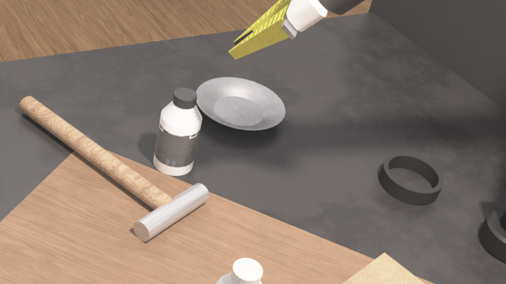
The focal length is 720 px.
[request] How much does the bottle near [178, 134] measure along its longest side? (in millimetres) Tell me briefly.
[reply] About 123mm.
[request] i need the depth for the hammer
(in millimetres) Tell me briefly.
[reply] 912mm, roughly.
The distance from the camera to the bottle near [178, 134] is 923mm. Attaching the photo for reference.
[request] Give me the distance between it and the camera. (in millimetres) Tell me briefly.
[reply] The depth is 923mm.
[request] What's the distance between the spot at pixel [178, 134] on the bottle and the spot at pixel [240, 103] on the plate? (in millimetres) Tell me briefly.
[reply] 226mm
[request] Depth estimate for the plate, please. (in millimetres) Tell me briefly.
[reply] 1130mm.
